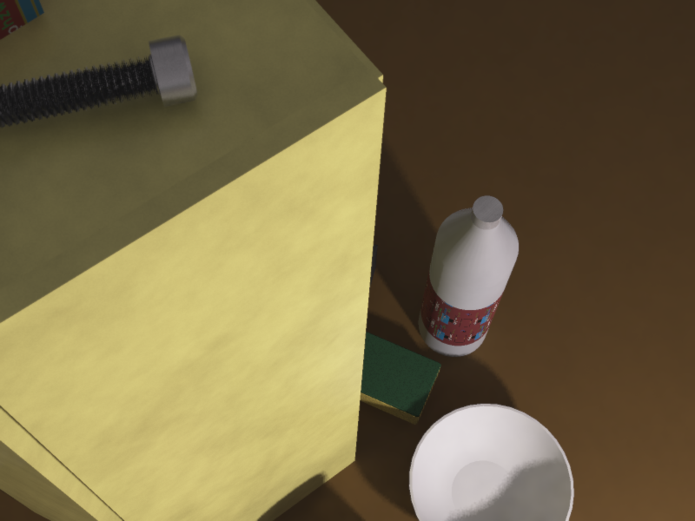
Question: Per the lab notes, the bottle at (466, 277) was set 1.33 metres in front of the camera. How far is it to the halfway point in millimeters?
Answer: 665 mm.

